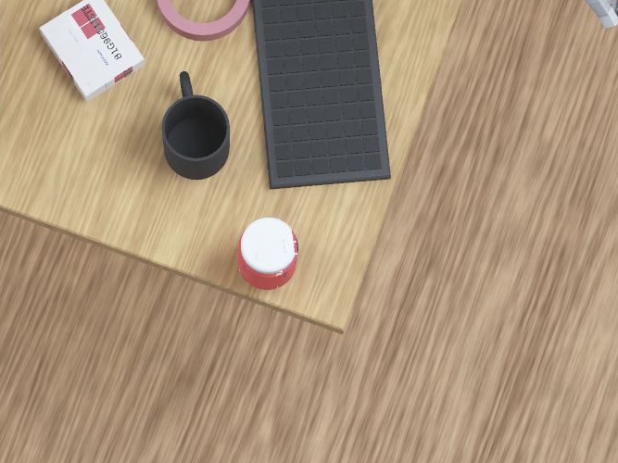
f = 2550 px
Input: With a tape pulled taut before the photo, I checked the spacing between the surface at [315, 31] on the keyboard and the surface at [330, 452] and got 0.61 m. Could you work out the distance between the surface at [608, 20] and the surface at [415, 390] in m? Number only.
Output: 0.83
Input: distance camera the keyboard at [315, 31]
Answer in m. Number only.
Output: 2.05
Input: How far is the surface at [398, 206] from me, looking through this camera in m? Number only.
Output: 2.58
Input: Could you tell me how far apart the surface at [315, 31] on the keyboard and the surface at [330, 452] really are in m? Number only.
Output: 0.61
